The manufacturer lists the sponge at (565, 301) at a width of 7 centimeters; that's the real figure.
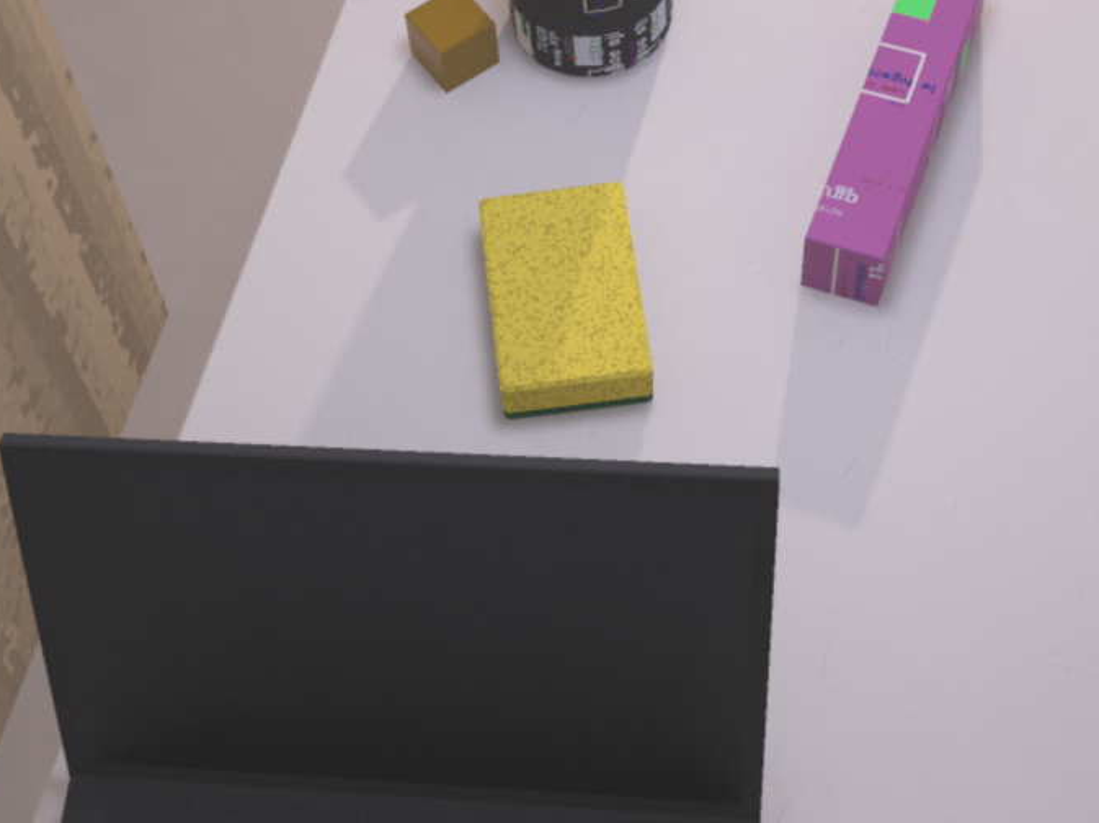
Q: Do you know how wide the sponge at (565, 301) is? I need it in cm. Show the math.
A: True span ≈ 7.0 cm (your figure)
There's nothing to calculate: the width is 7.0 cm.
